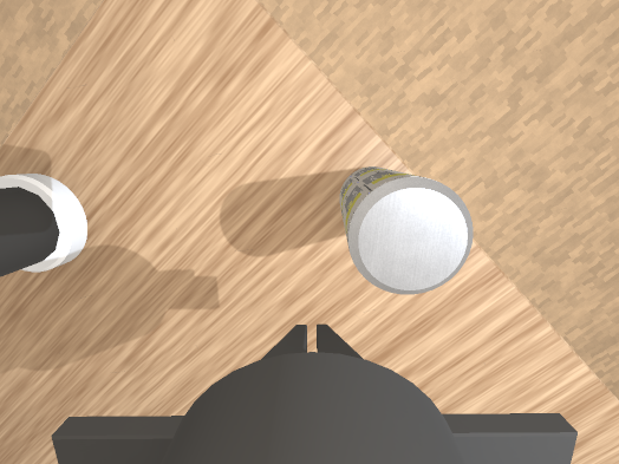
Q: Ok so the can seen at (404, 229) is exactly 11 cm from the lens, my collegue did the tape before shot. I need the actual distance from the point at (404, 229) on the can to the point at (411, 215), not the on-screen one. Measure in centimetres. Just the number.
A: 0.6
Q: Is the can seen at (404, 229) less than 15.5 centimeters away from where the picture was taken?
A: yes
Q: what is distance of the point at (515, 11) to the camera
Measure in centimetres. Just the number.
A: 82.4
